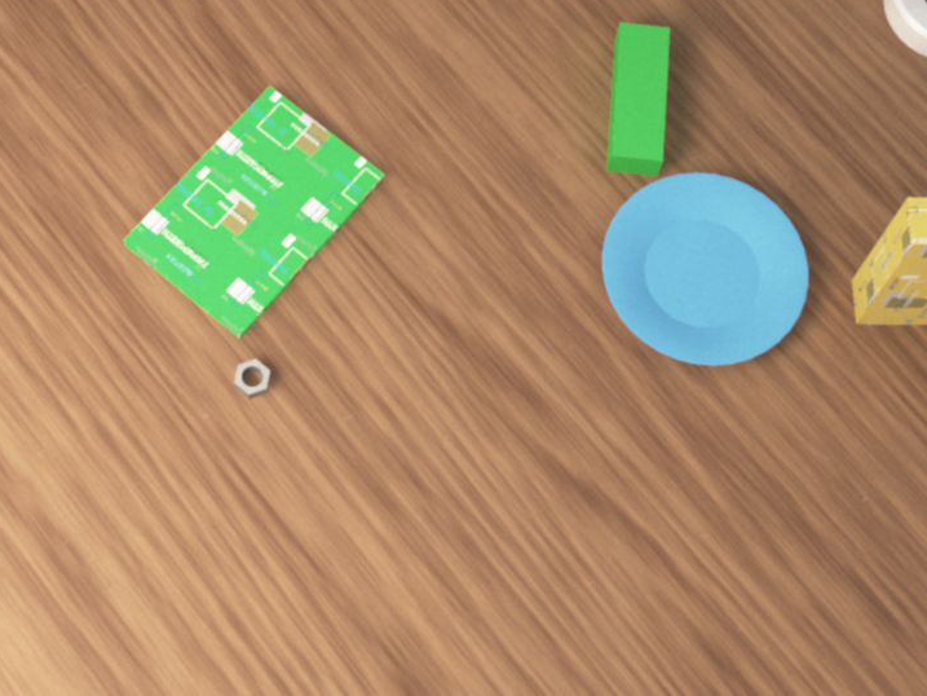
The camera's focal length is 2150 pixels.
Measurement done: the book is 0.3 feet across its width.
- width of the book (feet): 0.3
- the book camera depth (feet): 4.2
